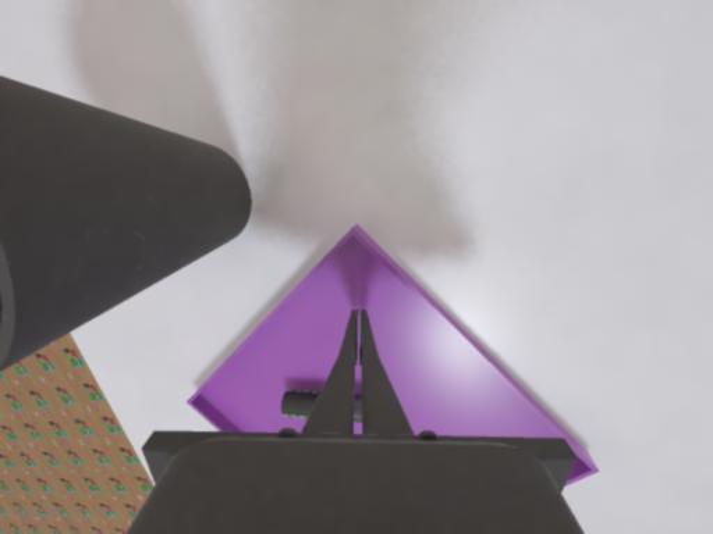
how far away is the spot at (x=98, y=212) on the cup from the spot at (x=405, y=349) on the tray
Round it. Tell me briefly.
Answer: roughly 5 in
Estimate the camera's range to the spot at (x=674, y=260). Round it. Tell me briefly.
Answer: 5 in from the camera.
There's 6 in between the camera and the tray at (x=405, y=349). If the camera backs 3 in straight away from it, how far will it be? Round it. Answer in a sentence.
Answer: It works out to 9 in.
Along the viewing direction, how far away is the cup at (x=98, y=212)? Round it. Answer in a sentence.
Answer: The camera is 3 in from the cup at (x=98, y=212).
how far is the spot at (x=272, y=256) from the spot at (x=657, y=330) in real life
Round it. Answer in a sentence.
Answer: I get 7 in.
